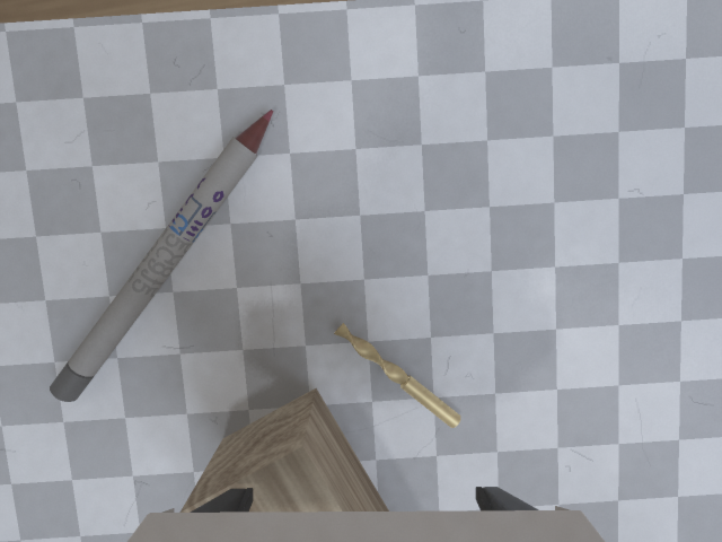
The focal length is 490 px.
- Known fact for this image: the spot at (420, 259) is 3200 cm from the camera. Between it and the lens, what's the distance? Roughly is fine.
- Roughly 20 cm. The 3200 cm figure must have the wrong number or unit.
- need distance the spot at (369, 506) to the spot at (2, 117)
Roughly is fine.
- 21 cm.
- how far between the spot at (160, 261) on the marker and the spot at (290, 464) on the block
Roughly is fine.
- 9 cm.
